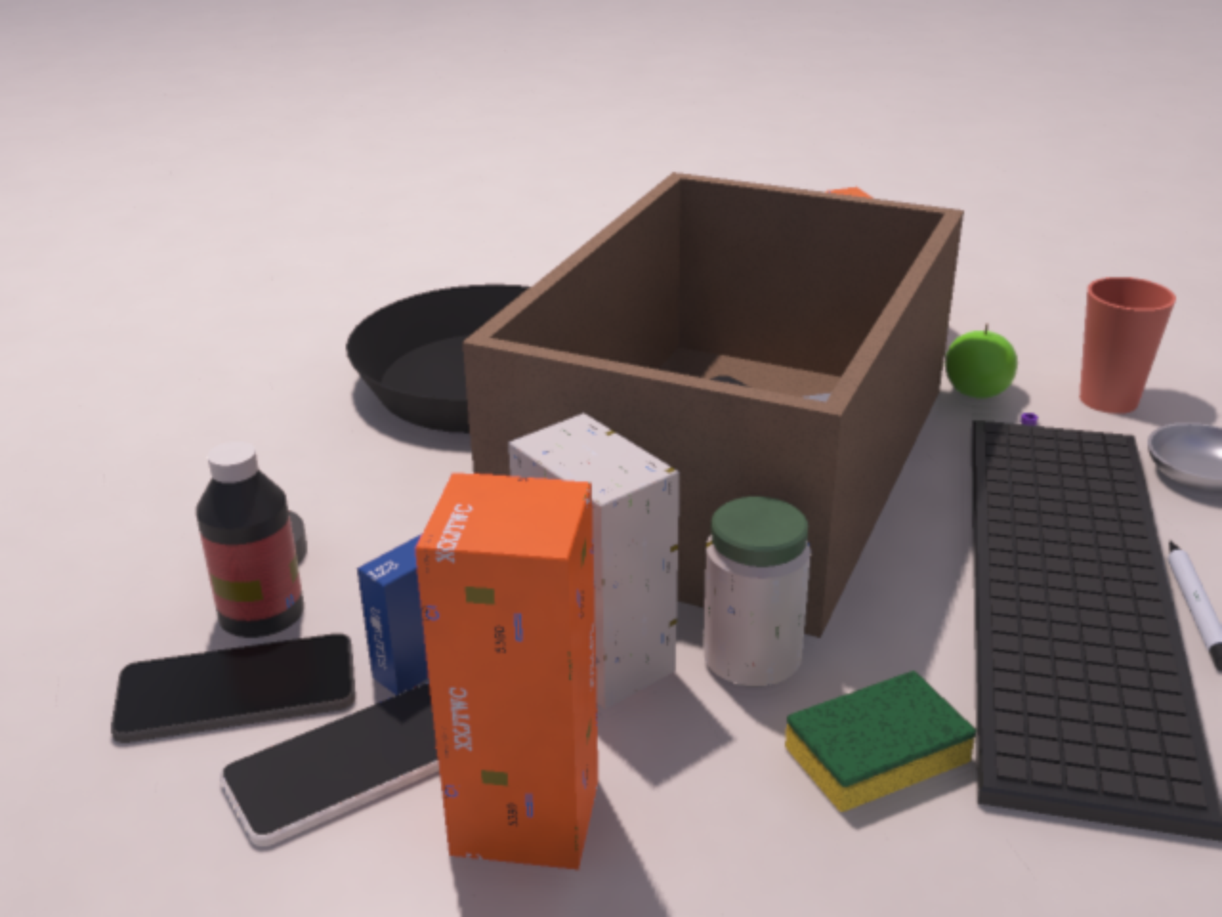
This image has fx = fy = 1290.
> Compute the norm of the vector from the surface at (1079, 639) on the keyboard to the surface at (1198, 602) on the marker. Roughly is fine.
roughly 10cm
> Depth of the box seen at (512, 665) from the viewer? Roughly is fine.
roughly 63cm
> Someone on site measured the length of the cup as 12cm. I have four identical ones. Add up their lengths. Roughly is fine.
48cm
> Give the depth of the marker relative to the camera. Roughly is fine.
roughly 87cm
